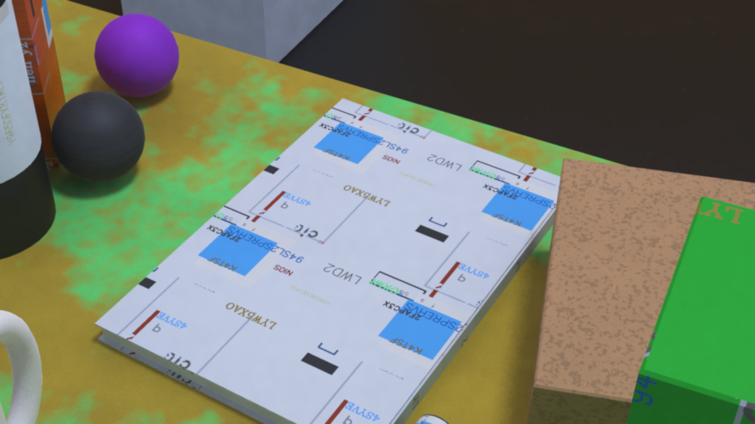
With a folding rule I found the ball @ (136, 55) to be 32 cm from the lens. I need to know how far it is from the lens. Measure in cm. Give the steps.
Distance ≈ 32.0 cm, as given
So the depth is 32.0 cm.
